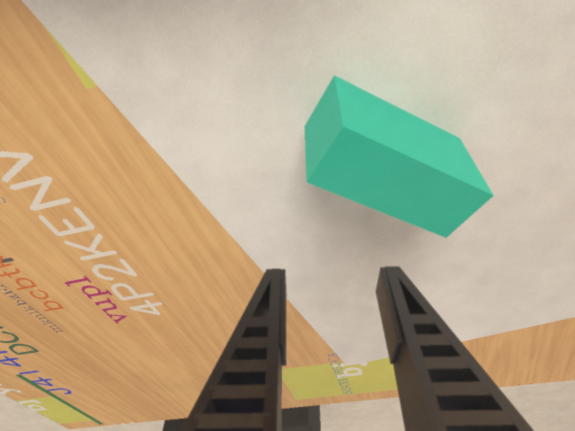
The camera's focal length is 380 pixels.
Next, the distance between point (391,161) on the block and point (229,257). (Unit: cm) 11.9
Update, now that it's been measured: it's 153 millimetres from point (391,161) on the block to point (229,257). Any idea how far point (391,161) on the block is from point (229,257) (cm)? 15.3
